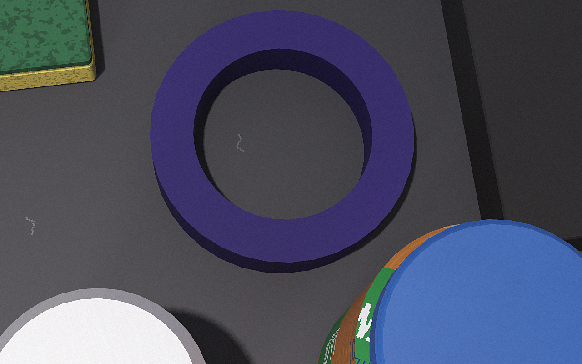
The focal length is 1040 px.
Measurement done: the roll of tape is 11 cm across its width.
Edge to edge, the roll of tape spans 11 cm.
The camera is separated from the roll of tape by 44.8 cm.
